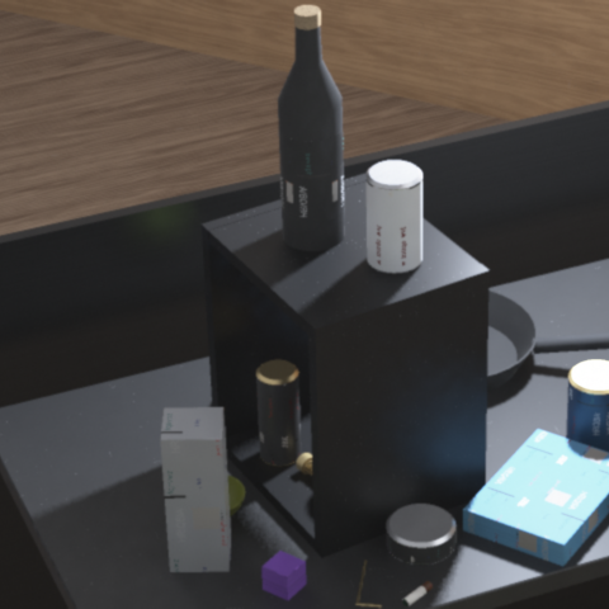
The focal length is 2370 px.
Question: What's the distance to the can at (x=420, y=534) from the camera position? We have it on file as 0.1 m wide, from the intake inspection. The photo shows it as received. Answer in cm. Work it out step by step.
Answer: Physical size = 10.0 cm (your figure)
Edges: (386, 534), (454, 534)
Size in the image = 454 - 386 = 68 px
Distance from the camera = focal length * physical size / size in the image = 2370 * 10.0 / 68 = 348.5 cm
